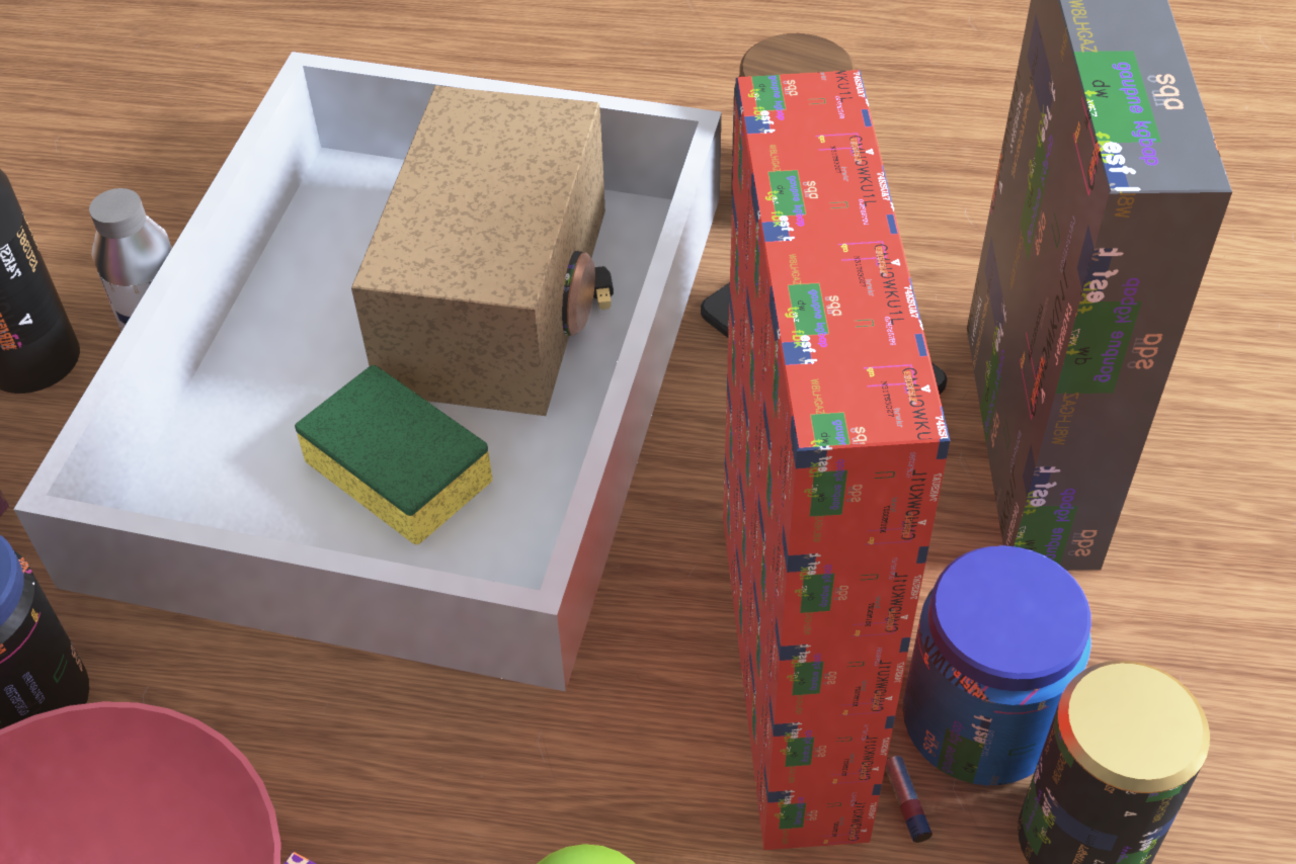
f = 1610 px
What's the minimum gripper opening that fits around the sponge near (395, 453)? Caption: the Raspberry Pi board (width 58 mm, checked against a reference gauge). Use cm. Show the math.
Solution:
Depth ≈ 93.8 cm
Endpoints: (357, 500), (430, 404)
Span in pixels = √((430 − 357)² + (500 − 404)²) = 121 px
Physical span = depth × span in pixels / focal length = 93.8 × 121 / 1610 = 7.0 cm
